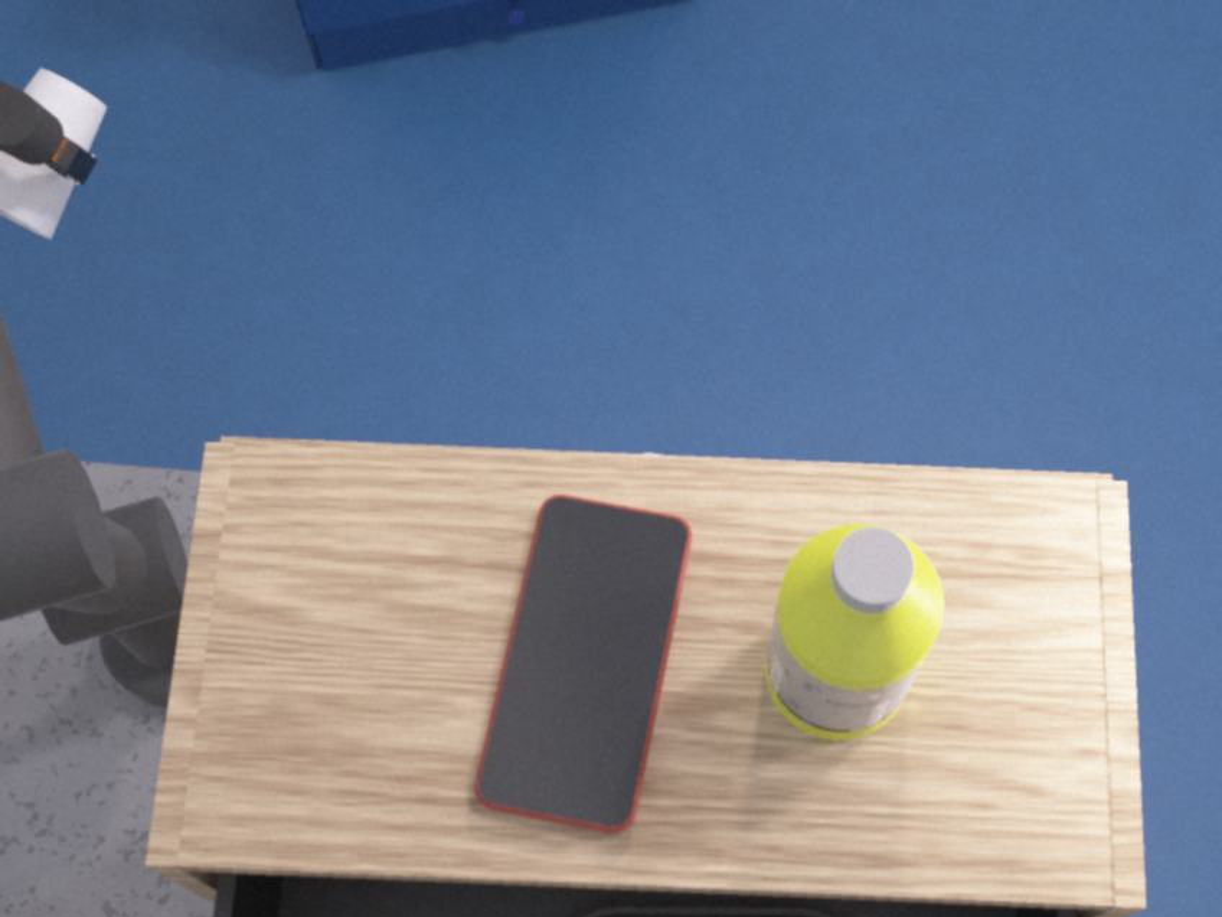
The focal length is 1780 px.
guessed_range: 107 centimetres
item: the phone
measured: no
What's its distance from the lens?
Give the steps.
Physical size ≈ 14.8 cm
Edge pixels: (550, 822), (615, 504)
Size in pixels = √((615 - 550)² + (822 - 504)²) = 325 px
Distance = focal length · physical size / size in pixels = 1780 · 14.8 / 325 = 81.1 cm
